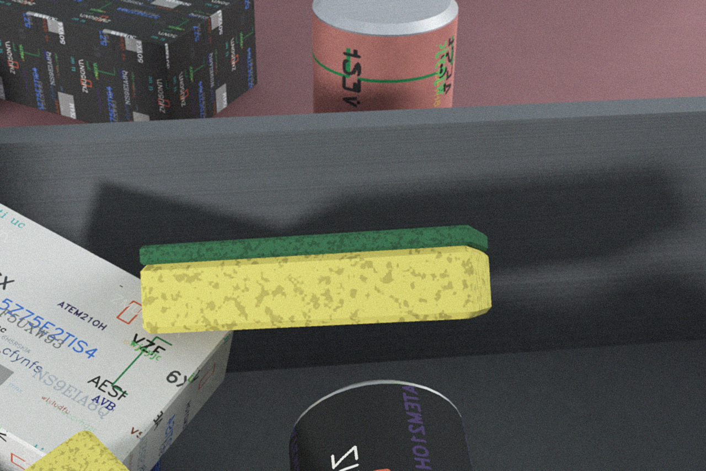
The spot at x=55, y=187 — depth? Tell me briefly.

The camera is 41.7 cm from the spot at x=55, y=187.

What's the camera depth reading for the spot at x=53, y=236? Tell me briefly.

Maybe 37 cm.

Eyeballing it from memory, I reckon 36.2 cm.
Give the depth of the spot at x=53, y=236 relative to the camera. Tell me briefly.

I'd say 37 cm.

